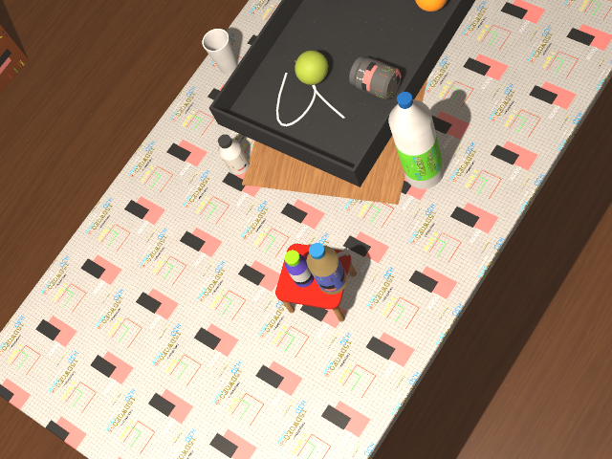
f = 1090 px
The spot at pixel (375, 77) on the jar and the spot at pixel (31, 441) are 1.44 m apart.
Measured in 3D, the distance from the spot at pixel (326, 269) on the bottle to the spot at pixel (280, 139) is 0.43 m.
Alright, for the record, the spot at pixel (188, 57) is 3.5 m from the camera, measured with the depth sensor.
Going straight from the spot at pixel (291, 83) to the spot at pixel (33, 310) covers 0.8 m.
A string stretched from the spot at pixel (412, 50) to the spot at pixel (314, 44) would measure 0.24 m.
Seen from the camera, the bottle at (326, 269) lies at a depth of 2.14 m.
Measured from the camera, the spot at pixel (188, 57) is 3.5 m away.
